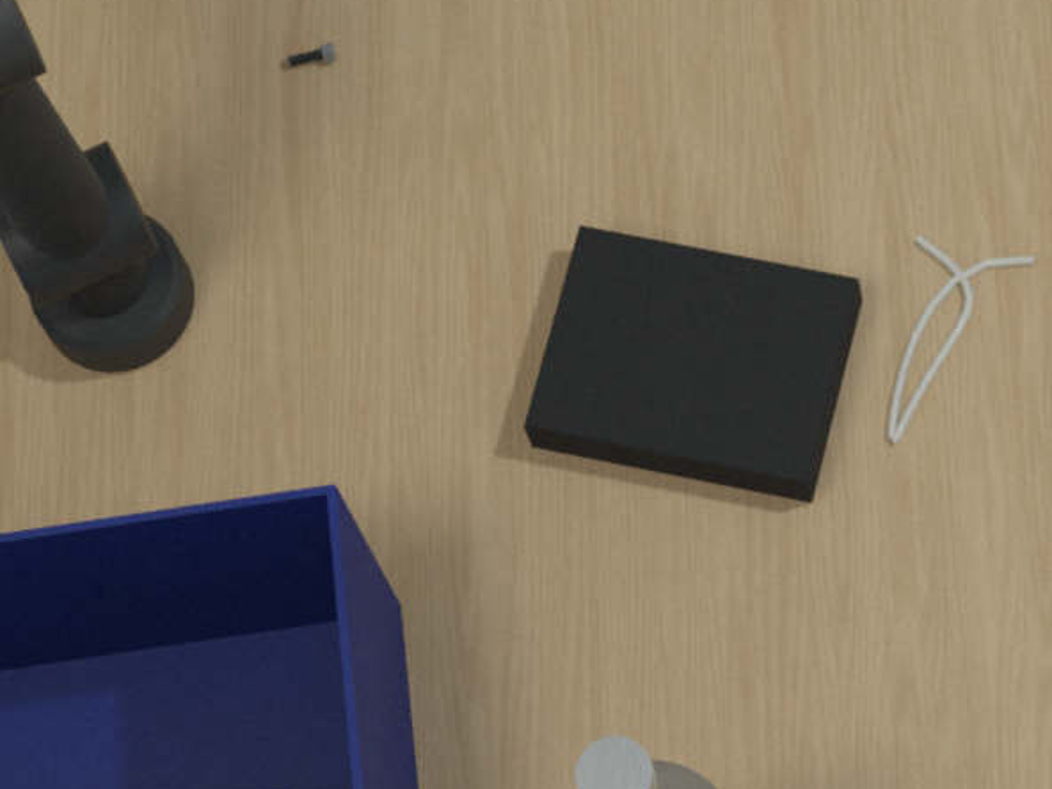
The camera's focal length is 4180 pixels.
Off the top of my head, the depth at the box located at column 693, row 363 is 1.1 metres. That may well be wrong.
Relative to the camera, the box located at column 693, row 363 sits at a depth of 1.95 metres.
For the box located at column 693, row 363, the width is 0.14 metres.
